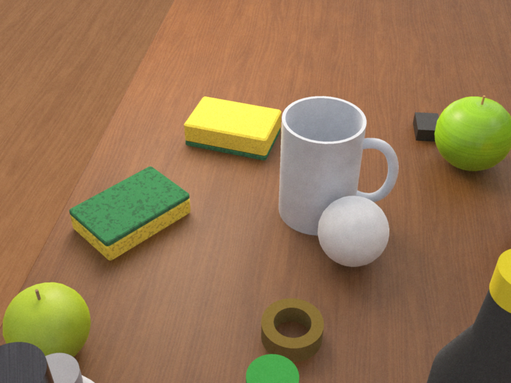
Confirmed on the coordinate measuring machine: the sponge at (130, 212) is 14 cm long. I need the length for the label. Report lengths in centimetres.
14 cm
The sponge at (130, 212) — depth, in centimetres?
Approx. 85.5 cm
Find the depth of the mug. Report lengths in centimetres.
Approx. 79.3 cm
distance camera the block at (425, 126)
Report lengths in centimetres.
Approx. 103 cm
